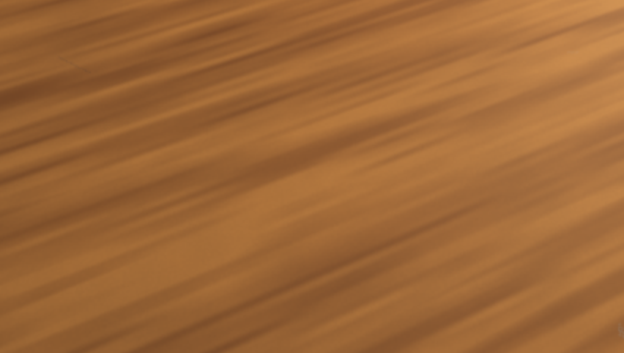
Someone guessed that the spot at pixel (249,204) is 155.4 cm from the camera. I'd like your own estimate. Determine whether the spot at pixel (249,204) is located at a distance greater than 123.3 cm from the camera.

No

